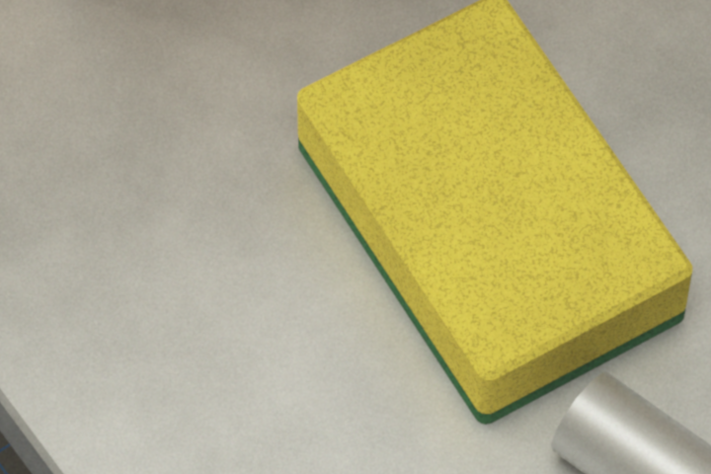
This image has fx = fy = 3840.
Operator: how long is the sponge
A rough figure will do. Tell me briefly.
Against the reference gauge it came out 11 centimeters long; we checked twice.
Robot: It's 11 centimeters long.
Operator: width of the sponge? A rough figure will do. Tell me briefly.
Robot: 7 centimeters
